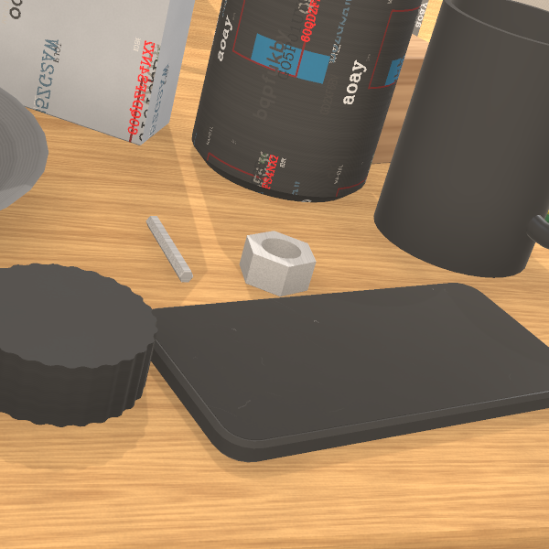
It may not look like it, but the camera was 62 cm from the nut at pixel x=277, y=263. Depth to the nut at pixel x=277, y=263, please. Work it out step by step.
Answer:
Depth ≈ 62.0 cm, as given
Answer: 62.0 cm
